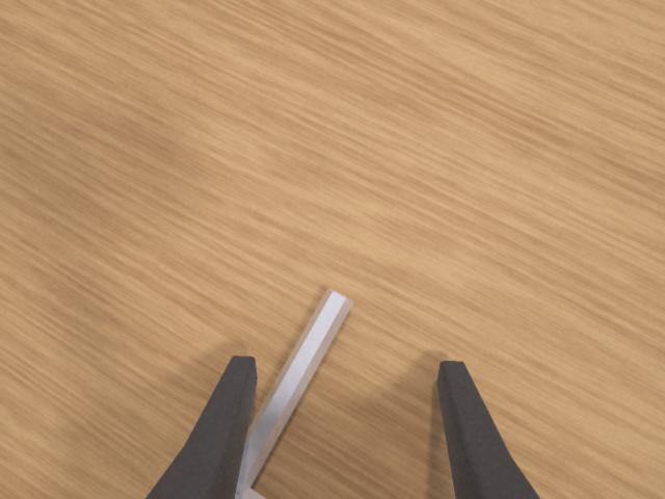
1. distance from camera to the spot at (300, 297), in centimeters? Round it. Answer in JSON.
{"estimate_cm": 15}
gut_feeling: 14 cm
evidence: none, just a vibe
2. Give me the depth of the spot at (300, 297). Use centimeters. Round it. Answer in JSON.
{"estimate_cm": 15}
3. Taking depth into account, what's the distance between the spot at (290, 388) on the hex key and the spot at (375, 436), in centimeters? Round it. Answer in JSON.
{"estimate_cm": 3}
